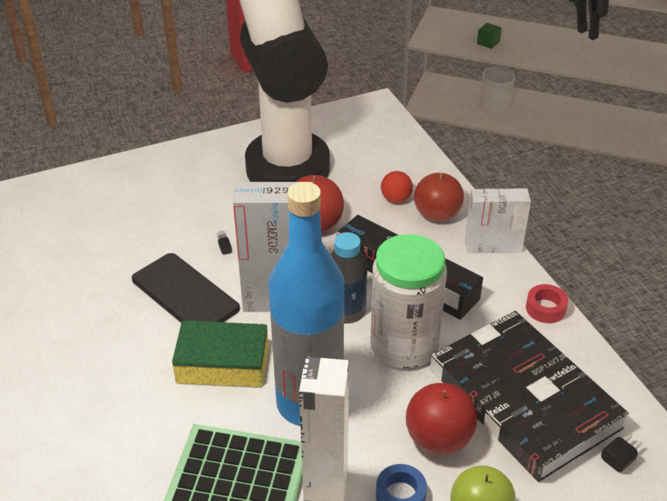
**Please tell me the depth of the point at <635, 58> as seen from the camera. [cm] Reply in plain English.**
The point at <635, 58> has a depth from the camera of 256.8 cm.

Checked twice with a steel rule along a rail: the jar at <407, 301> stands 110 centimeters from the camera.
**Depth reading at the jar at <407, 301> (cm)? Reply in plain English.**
The z-distance from the camera to the jar at <407, 301> is 110 cm.

